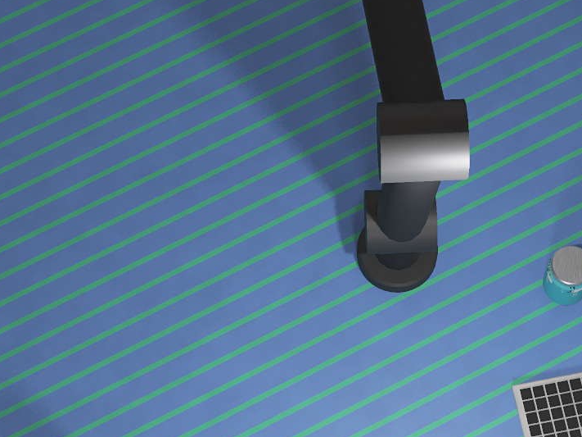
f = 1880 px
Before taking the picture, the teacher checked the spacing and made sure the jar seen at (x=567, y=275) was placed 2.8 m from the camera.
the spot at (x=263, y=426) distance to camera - 2.8 m
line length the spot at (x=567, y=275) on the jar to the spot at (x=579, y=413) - 0.2 m
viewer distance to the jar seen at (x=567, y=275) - 2.8 m
